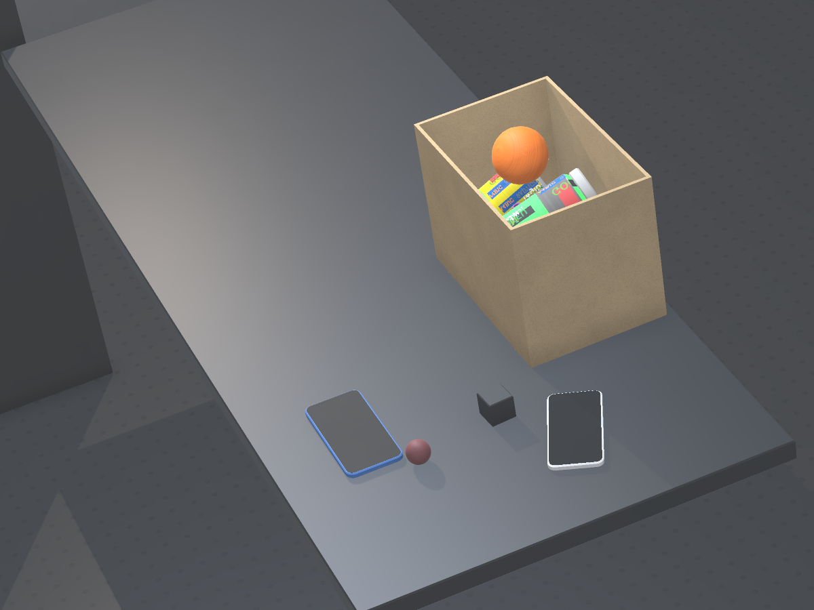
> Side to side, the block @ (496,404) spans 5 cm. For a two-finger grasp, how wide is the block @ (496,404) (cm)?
5
